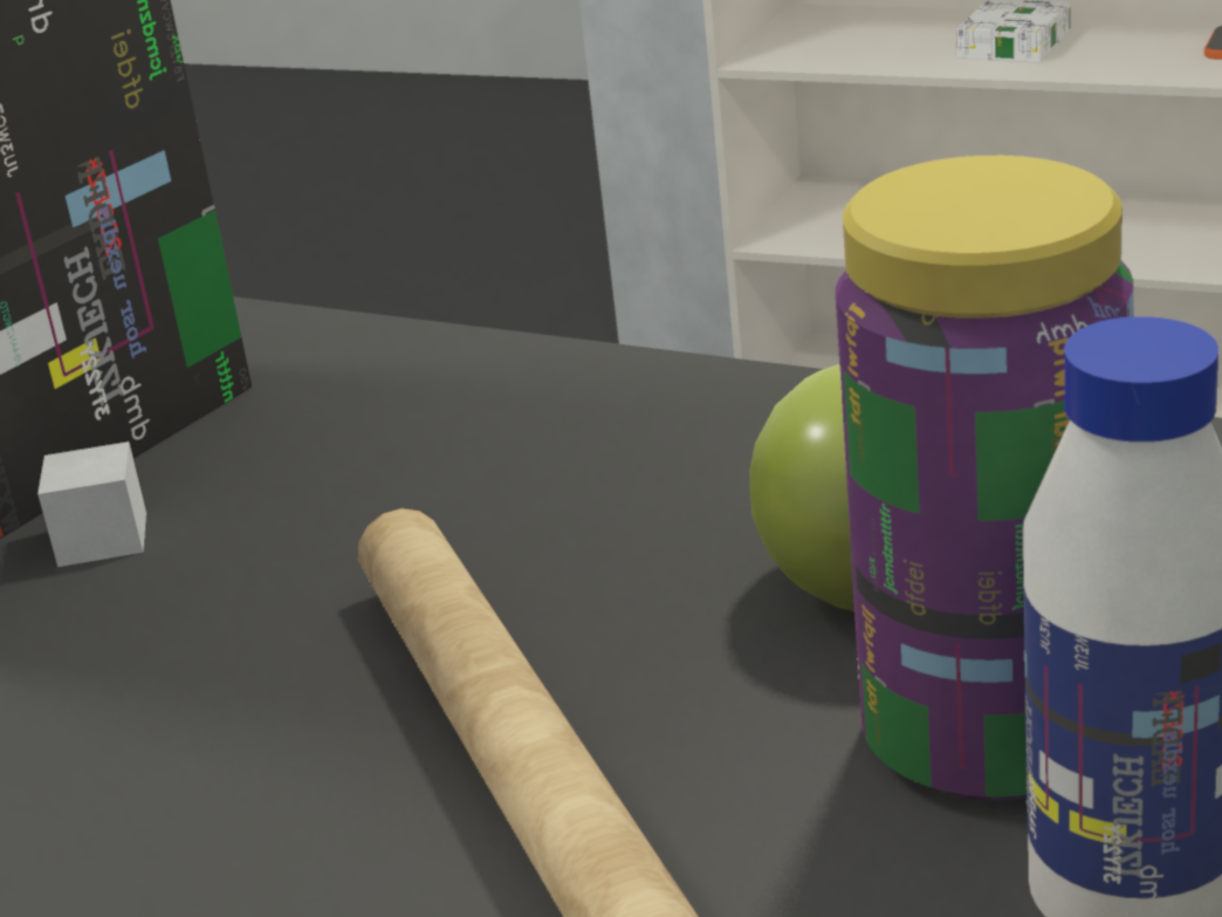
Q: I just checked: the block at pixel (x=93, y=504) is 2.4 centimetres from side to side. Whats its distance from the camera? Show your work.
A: Real size ~ 2.4 cm (as stated)
Edges: (44, 512), (141, 496)
Size in the image = sqrt((141 - 44)**2 + (512 - 496)**2) = 98 px
Focal length ~ 2090 px
Distance from the camera = focal length * real size / size in the image = 2090 * 2.4 / 98 = 51.2 cm
